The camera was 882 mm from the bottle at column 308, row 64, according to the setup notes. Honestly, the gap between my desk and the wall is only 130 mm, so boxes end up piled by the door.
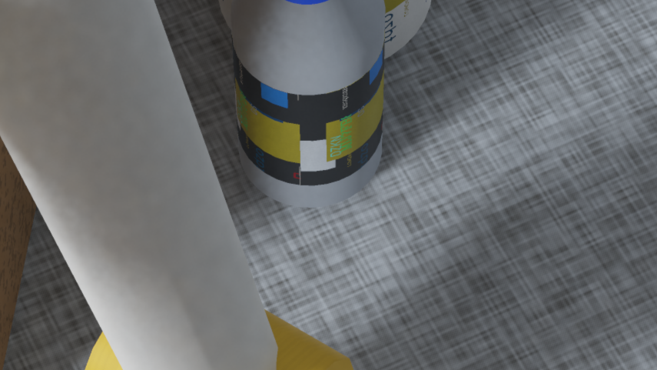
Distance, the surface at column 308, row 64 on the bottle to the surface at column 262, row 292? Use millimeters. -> 97 mm.
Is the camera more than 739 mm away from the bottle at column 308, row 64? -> Yep.
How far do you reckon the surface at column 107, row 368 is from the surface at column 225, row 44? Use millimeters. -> 233 mm.
